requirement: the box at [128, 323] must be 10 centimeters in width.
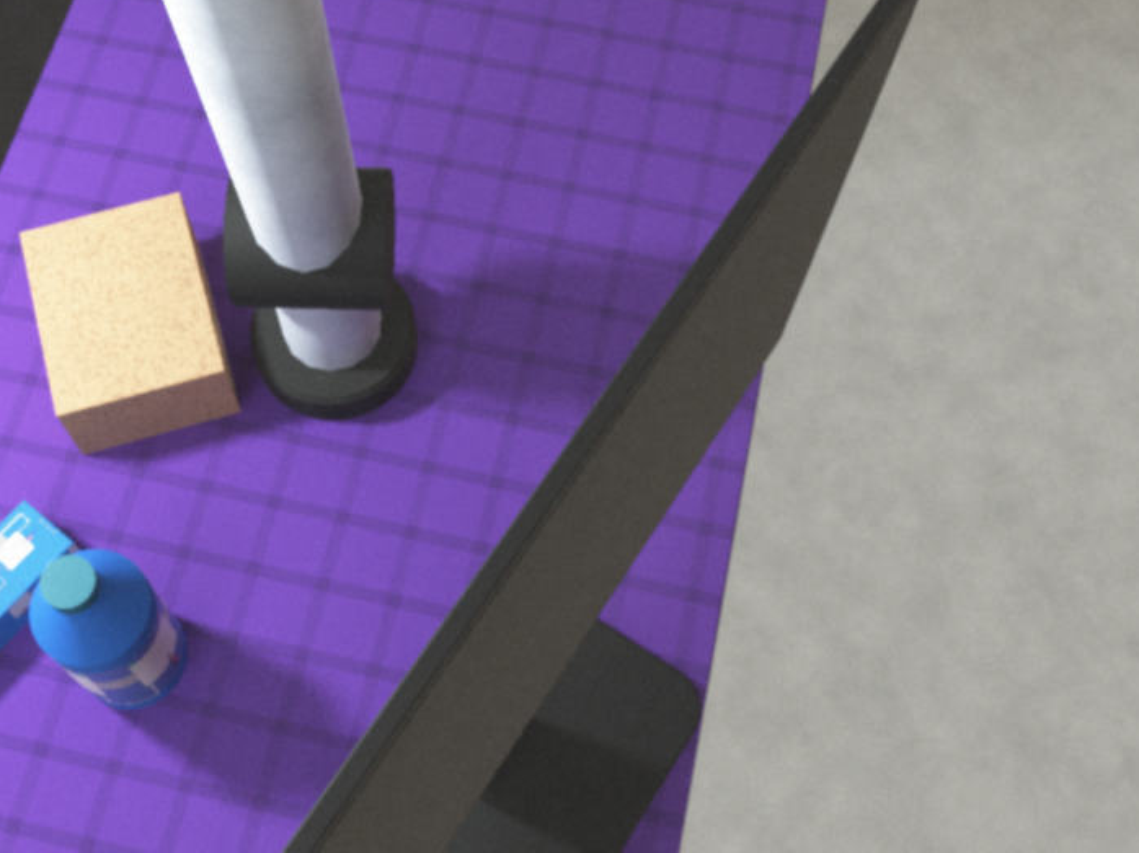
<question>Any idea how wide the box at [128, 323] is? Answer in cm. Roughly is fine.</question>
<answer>11 centimeters.</answer>
